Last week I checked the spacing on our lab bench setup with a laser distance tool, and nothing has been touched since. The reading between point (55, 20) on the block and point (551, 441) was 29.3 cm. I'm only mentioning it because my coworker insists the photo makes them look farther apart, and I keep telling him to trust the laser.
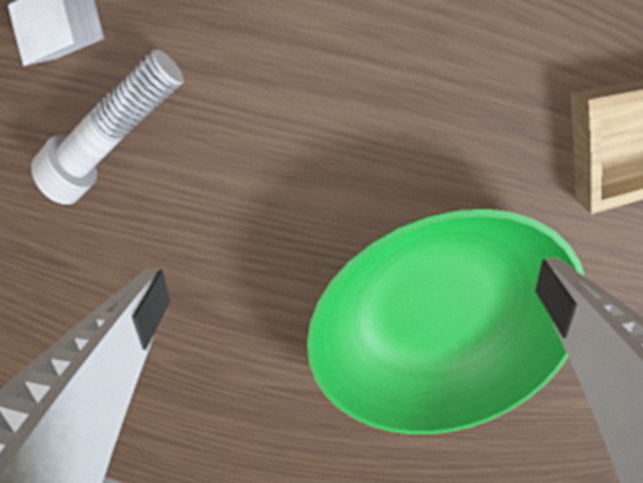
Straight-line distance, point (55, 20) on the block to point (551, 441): 29.3 cm.
